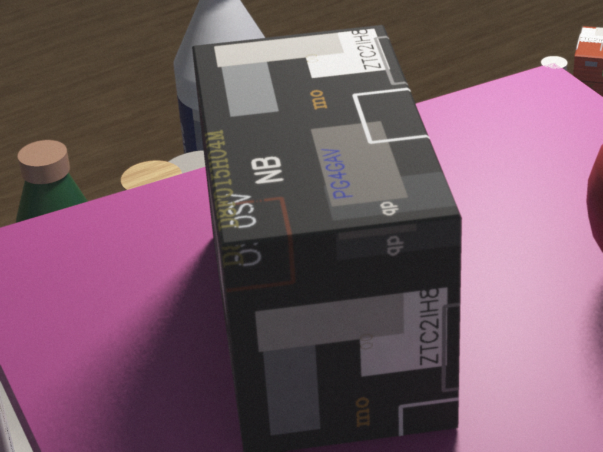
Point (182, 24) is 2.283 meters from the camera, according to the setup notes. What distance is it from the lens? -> 2.283 meters
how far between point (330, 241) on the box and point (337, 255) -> ~0.004 meters
